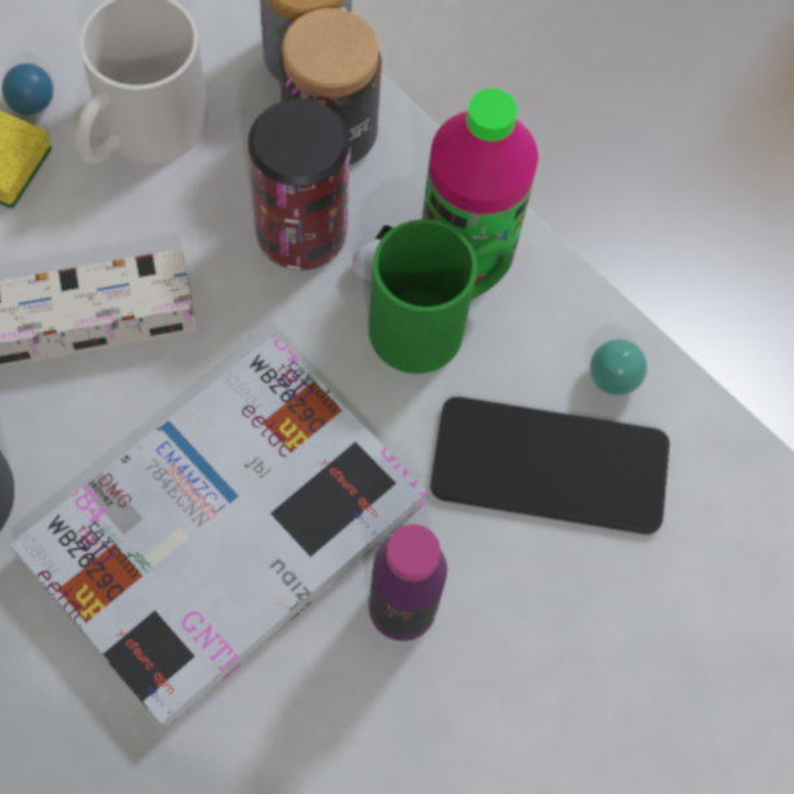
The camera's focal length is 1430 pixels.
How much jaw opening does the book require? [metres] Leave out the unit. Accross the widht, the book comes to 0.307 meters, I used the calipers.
0.307
